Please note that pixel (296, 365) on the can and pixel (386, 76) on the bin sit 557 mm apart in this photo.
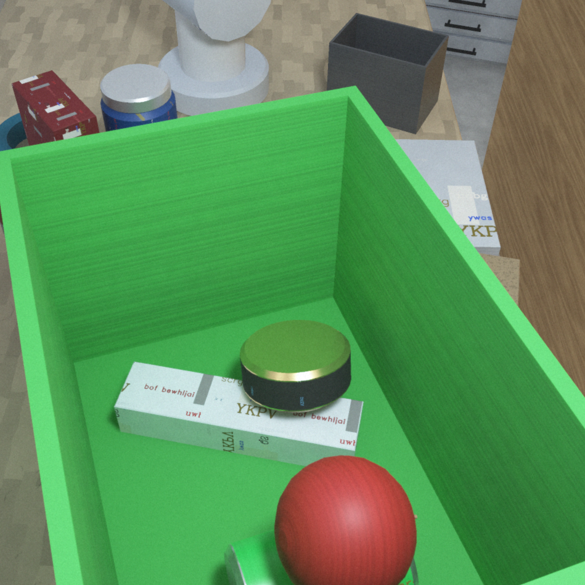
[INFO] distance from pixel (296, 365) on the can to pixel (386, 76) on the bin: 557 mm.
